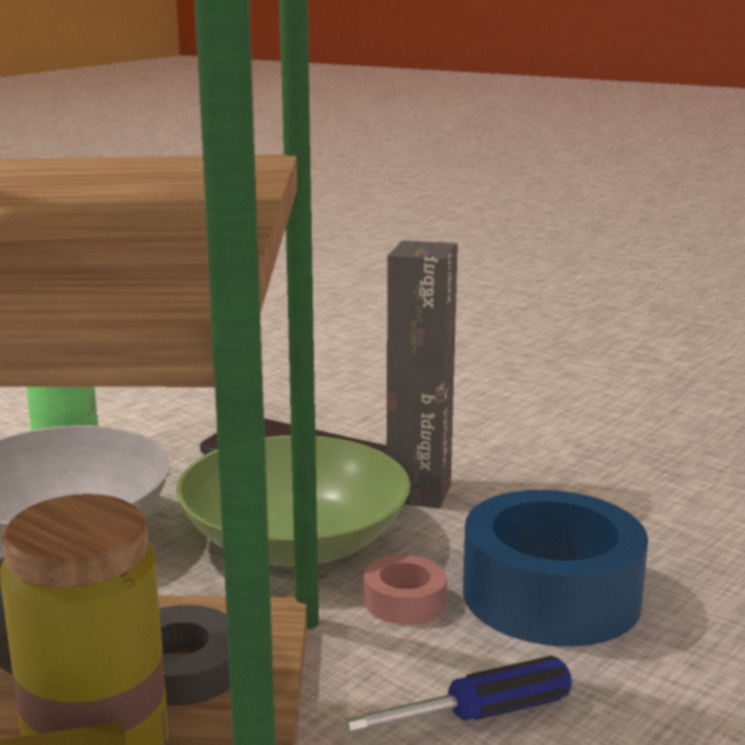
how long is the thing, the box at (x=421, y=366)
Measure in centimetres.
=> 19.5 centimeters
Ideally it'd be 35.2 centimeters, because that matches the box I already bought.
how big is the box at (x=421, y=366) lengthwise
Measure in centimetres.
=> 19.5 centimeters
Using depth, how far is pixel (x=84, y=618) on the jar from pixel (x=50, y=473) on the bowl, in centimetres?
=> 36.8 centimeters
